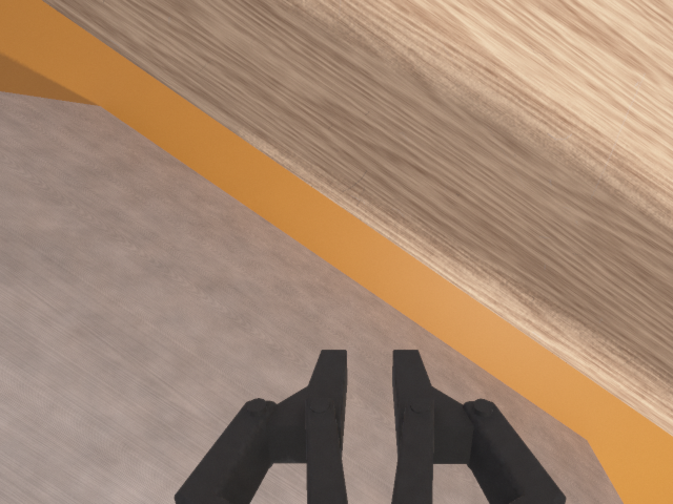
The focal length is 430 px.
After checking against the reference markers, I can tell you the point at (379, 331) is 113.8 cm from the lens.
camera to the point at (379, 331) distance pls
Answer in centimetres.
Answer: 113.8 cm
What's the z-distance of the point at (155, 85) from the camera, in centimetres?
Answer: about 134.7 cm
